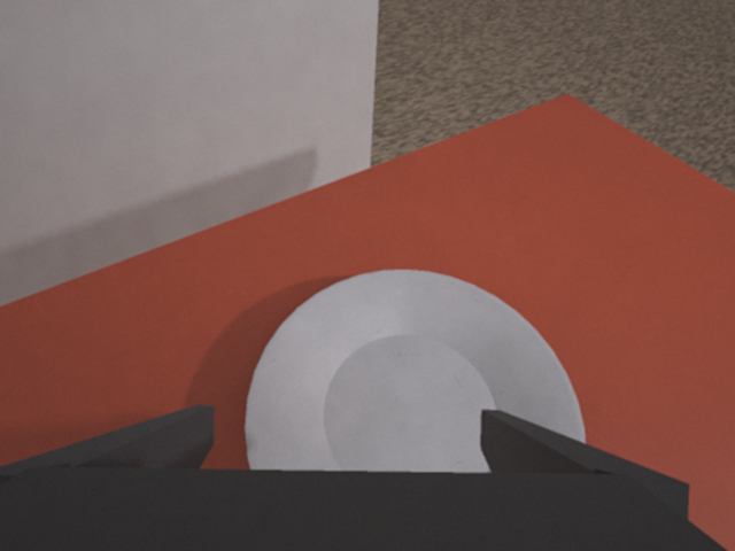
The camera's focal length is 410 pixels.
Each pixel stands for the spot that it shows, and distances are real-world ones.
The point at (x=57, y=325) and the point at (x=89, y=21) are 38.1 cm apart.
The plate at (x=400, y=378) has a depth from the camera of 20.7 cm.
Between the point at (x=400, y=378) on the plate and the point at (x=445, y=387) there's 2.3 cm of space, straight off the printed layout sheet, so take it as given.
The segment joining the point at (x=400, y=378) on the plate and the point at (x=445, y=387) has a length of 2.3 cm.
